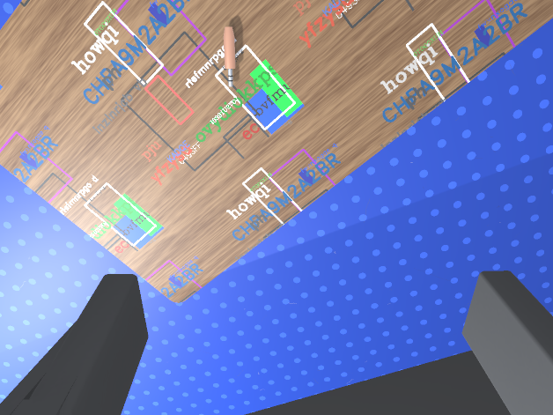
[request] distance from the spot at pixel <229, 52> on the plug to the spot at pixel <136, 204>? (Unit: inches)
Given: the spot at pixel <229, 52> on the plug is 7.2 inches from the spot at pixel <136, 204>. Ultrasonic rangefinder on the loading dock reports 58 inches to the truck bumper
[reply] 7.2
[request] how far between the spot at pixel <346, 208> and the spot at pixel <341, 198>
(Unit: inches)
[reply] 0.5
